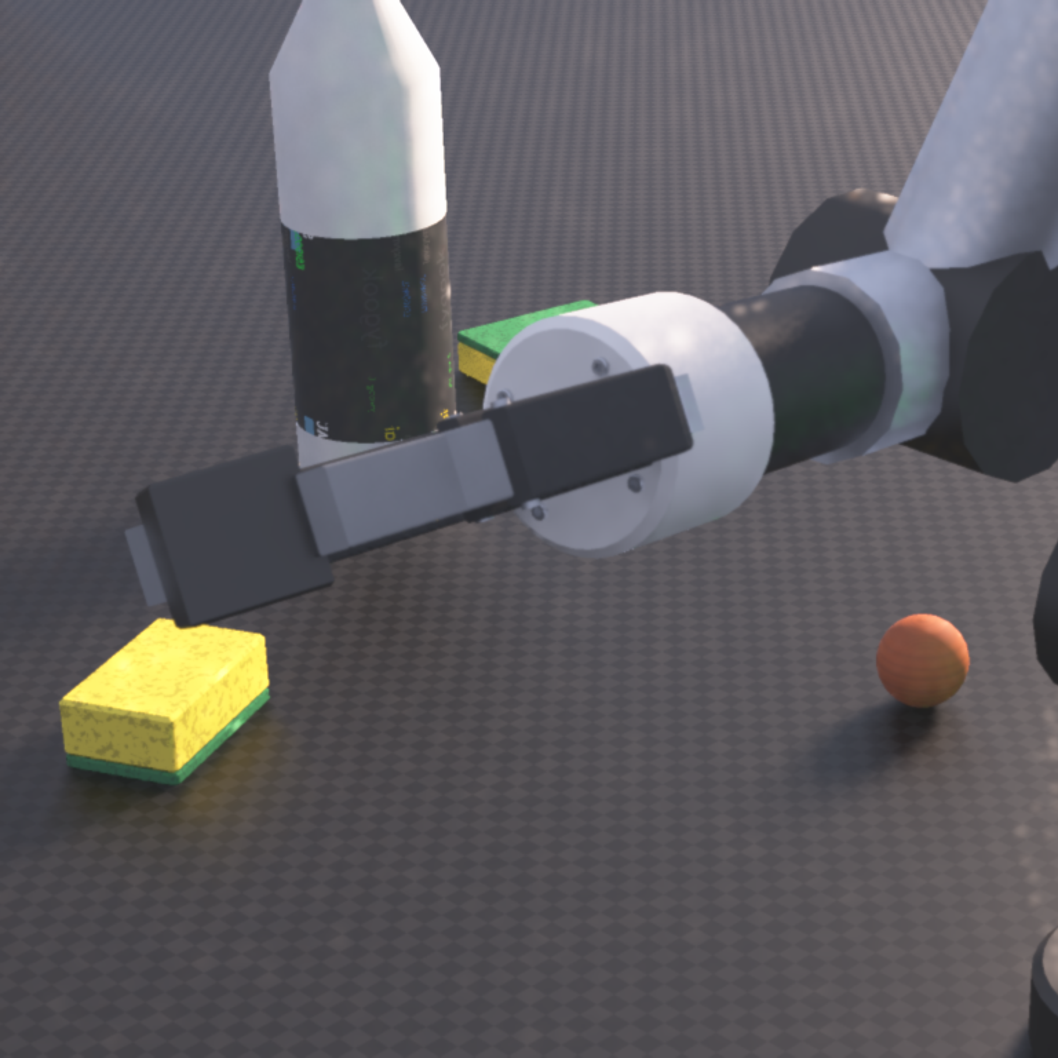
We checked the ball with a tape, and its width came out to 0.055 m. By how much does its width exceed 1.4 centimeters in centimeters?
4.1
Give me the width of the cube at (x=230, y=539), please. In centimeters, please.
4.6
